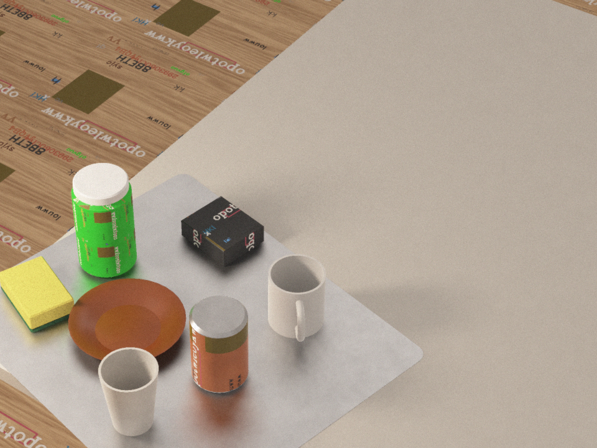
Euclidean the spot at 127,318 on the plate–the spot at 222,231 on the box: 0.19m
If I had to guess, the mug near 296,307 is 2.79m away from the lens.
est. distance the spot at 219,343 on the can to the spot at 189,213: 0.37m
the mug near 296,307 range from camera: 1.9m
